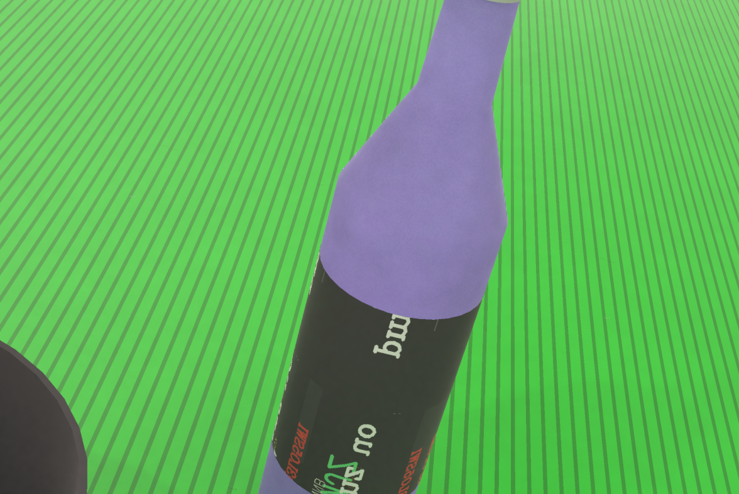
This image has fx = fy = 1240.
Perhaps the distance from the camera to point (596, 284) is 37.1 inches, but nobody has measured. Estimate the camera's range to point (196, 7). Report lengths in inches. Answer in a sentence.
The distance between the lens and point (196, 7) is 44.9 inches.
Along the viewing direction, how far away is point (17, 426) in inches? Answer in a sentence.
Point (17, 426) is at a depth of 20 inches.
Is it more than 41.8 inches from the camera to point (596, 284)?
no
